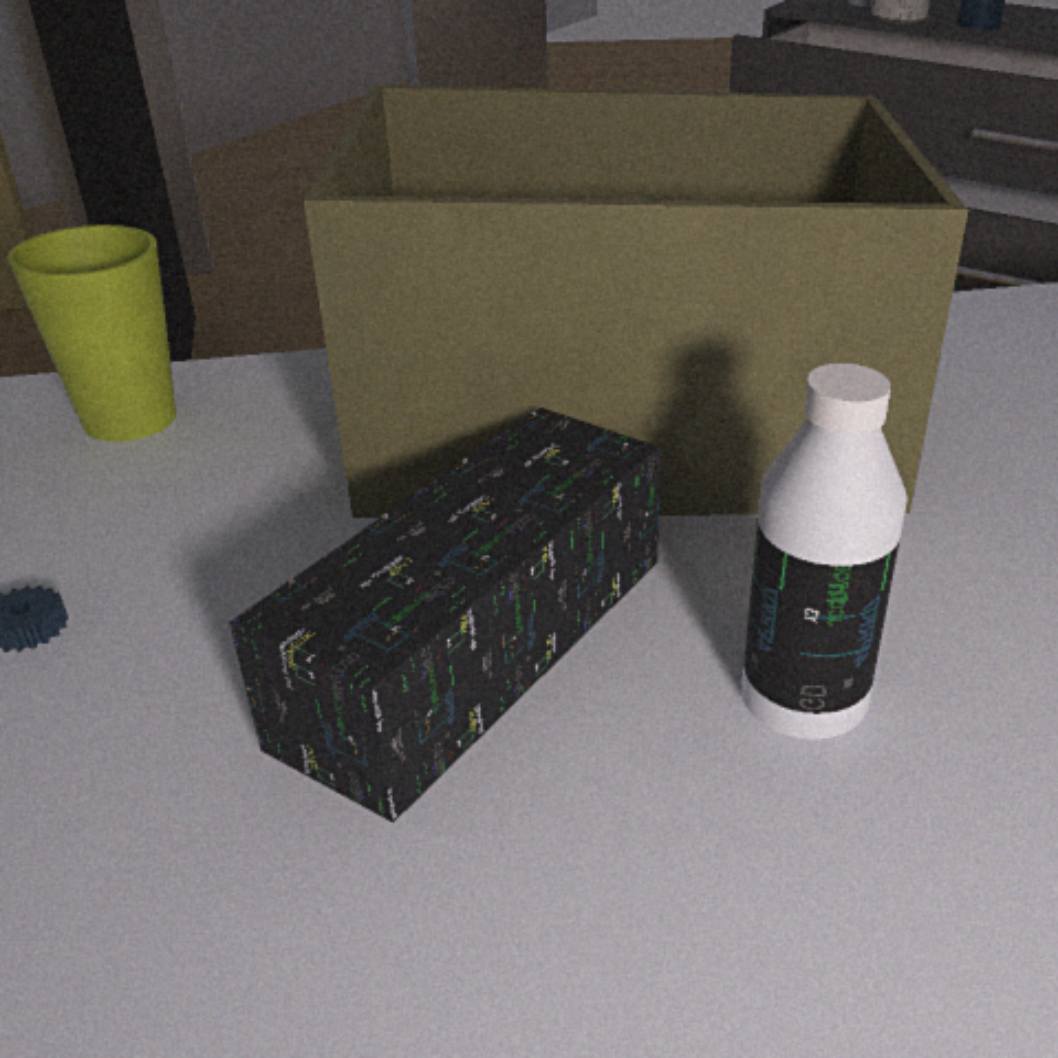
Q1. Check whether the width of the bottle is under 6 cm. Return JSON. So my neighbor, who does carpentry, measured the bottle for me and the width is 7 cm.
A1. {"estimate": false}

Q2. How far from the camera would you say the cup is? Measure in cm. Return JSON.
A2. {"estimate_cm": 79}

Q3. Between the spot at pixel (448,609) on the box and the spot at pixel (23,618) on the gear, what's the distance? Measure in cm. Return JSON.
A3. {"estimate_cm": 29}

